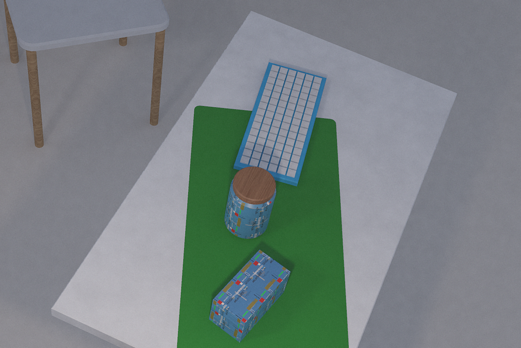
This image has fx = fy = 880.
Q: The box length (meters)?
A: 0.15 meters
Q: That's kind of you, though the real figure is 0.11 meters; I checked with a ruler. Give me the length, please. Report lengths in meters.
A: 0.11 meters
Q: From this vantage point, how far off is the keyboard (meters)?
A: 1.34 meters
